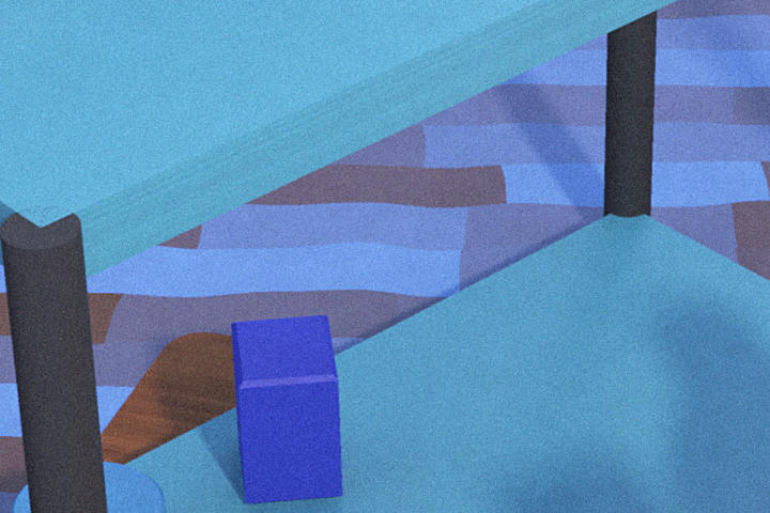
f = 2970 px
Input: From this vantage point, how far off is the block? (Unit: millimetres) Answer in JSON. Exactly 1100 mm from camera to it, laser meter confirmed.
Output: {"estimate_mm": 1100}
